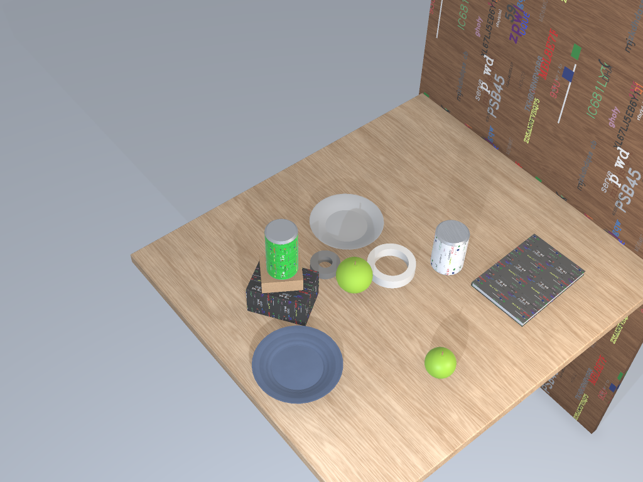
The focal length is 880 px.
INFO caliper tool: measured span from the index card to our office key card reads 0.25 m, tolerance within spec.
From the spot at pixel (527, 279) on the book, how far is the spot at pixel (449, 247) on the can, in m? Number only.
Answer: 0.2
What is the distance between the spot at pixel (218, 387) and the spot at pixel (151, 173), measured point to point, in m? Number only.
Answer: 0.92
